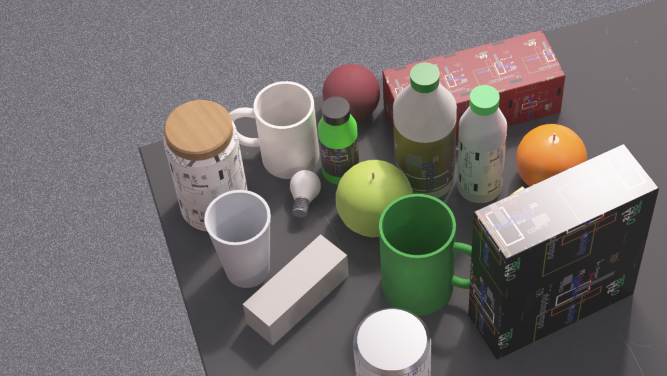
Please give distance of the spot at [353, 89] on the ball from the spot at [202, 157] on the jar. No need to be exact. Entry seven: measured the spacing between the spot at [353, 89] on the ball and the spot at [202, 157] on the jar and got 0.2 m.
0.2 m.
